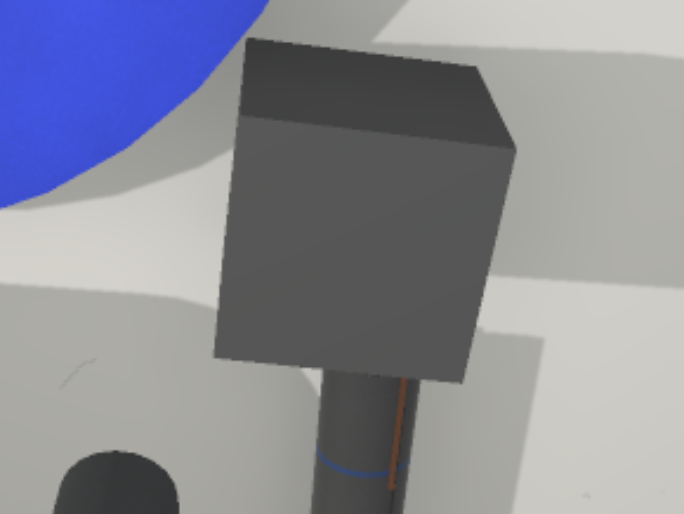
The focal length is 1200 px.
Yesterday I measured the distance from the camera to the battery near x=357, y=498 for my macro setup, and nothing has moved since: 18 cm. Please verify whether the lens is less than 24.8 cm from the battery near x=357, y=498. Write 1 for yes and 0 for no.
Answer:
1
